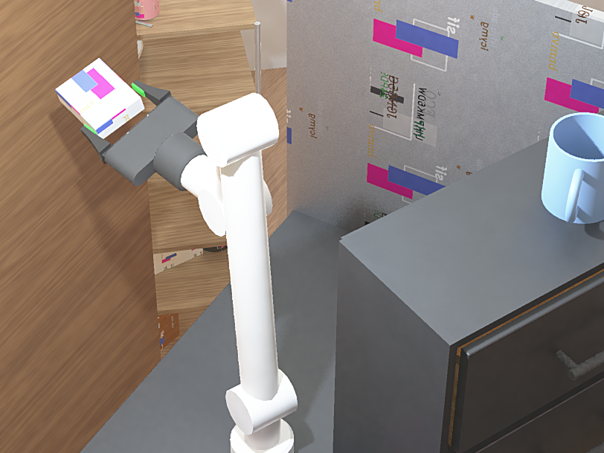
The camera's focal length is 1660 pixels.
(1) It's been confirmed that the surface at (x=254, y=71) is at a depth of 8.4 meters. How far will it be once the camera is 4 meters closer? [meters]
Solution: That comes to 4.4 meters.
